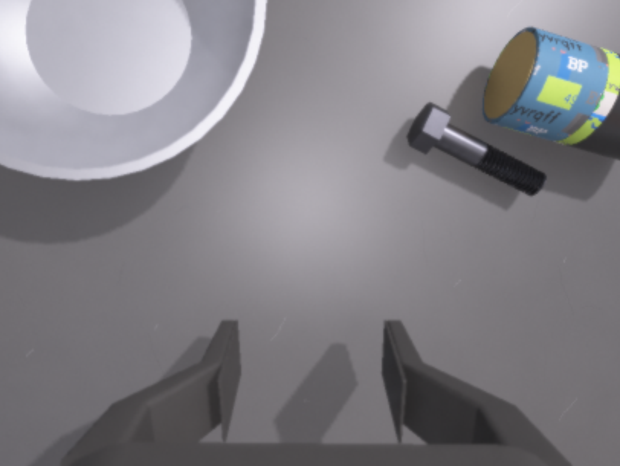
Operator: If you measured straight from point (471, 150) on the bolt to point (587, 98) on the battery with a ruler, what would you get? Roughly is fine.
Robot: 0.04 m.
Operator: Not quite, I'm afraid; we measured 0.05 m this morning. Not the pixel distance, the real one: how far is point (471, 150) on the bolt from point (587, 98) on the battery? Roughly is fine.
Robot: 0.05 m.
